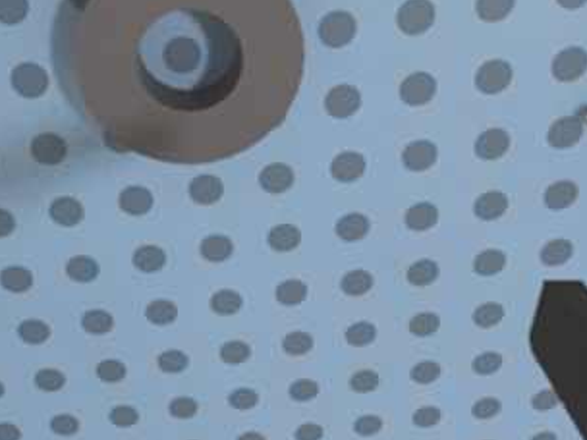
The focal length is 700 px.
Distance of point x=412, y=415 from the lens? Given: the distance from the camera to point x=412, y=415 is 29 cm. 29 cm
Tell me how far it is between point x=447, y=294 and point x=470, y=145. approx. 5.8 cm
